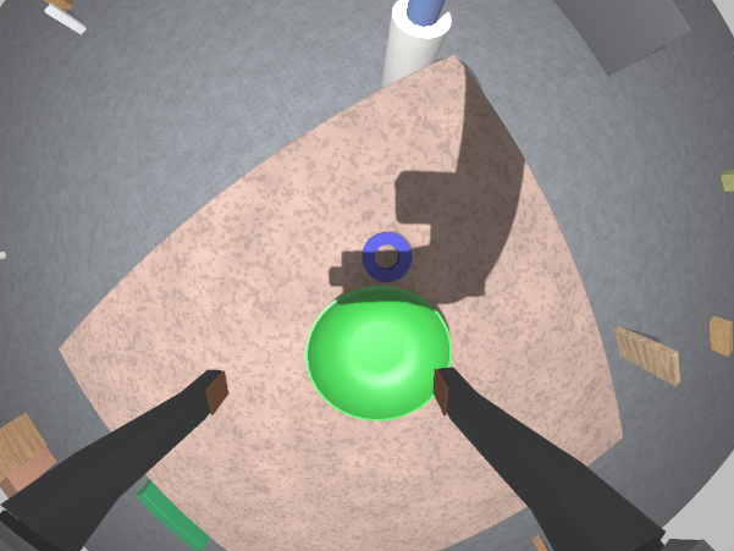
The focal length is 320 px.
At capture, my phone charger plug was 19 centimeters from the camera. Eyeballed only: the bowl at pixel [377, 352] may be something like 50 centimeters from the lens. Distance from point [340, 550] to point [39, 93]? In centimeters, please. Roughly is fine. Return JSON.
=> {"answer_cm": 287}
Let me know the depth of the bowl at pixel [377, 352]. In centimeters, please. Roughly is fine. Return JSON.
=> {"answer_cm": 45}
